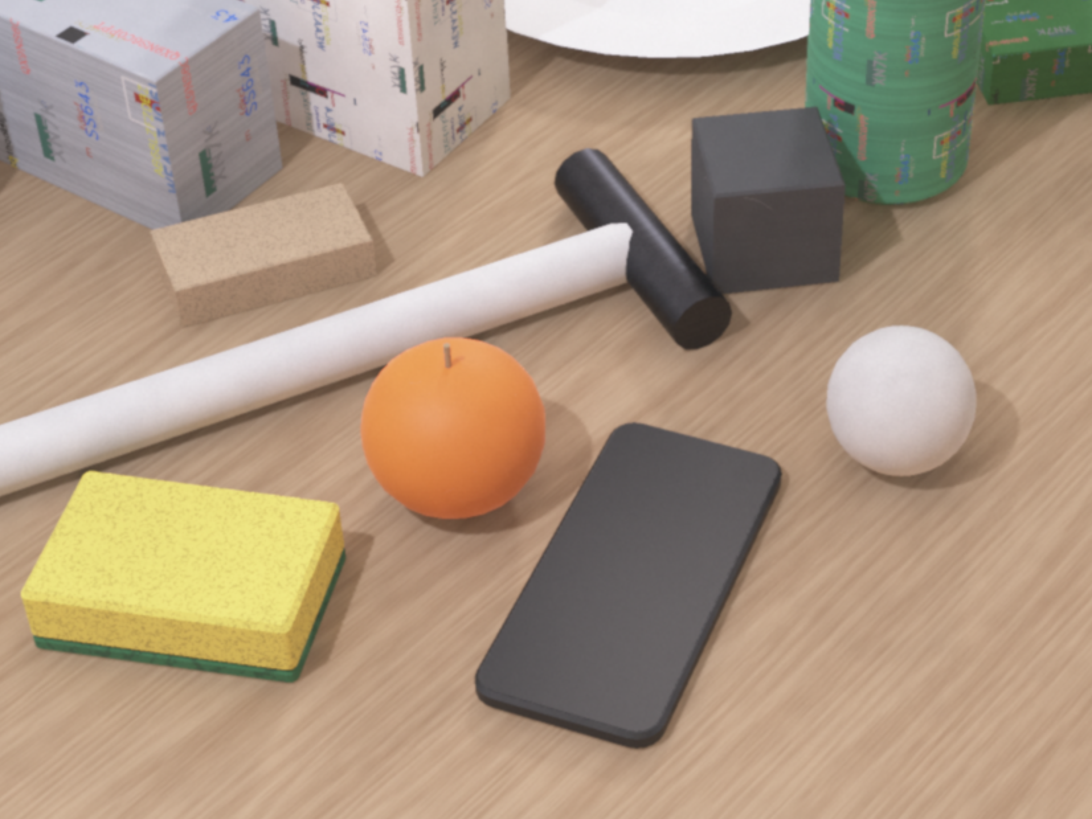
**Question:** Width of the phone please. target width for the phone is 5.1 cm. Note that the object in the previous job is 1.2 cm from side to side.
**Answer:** 7.1 cm

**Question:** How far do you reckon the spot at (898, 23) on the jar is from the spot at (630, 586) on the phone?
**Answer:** 26.4 cm

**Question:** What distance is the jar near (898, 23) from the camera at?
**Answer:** 92.3 cm

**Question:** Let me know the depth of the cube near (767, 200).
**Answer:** 91.5 cm

